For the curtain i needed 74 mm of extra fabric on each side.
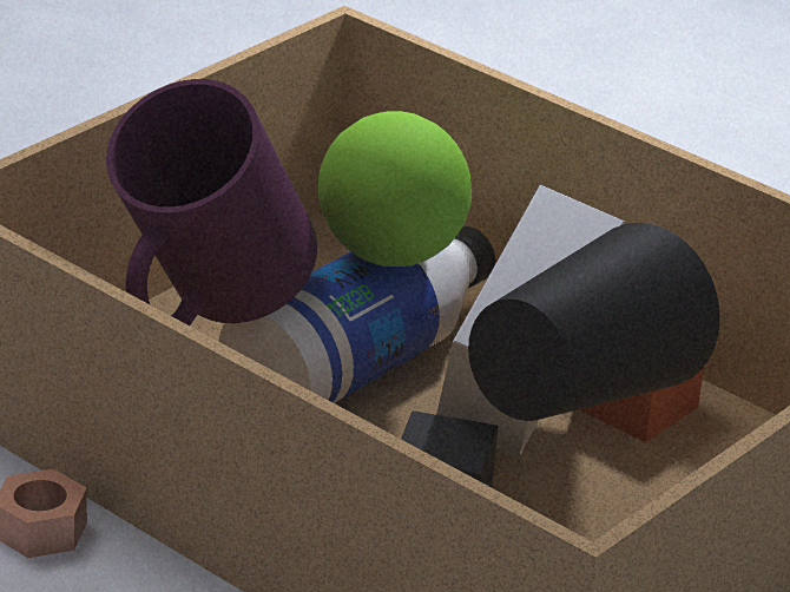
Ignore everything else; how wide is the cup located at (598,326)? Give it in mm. 67 mm
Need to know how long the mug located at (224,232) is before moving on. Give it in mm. 119 mm
